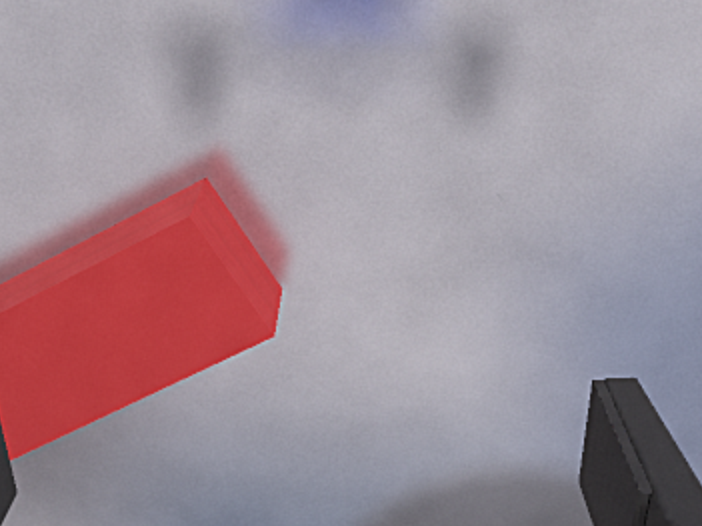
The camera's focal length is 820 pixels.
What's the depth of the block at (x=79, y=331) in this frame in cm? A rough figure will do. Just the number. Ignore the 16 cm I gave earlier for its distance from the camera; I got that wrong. 21
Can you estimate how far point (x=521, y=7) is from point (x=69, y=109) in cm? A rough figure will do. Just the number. 11
